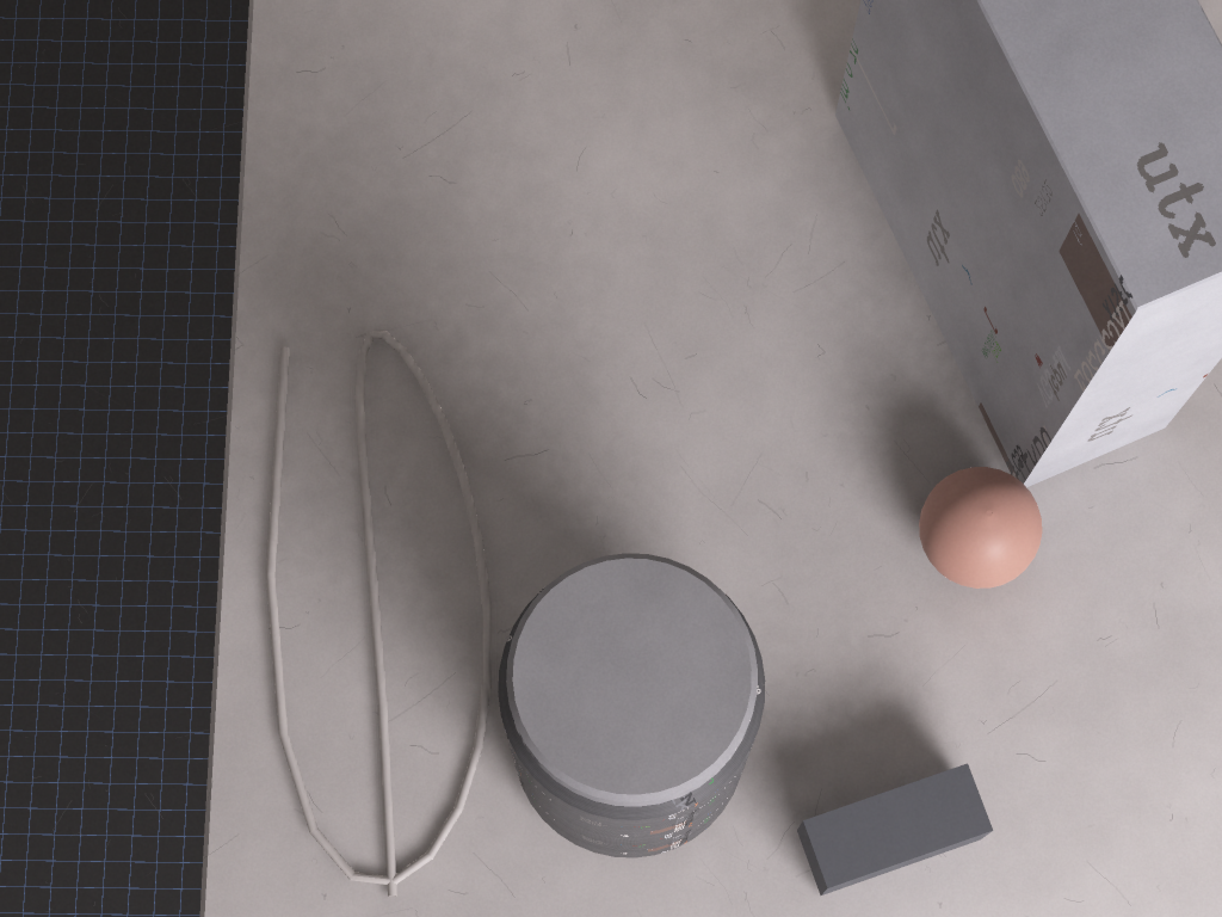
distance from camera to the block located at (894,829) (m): 0.845
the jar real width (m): 0.081
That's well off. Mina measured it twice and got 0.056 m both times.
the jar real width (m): 0.056
